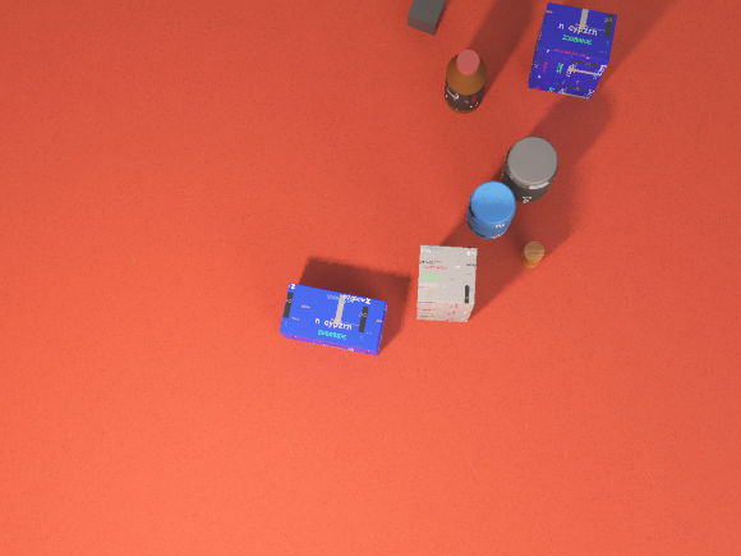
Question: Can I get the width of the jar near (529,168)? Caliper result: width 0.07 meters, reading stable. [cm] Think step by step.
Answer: True size = 7.0 cm (from the question)
No estimate is needed, so the answer is 7.0 cm.
